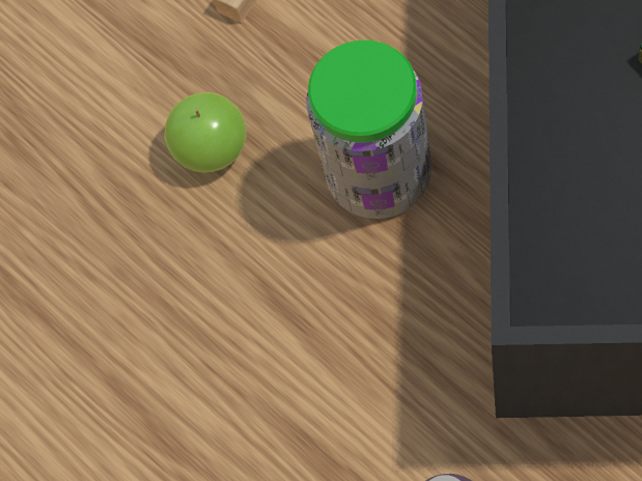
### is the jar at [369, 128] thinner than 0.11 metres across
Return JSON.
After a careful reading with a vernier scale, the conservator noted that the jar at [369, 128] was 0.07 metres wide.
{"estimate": true}

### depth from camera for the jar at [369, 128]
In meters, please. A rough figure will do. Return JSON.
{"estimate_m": 0.98}

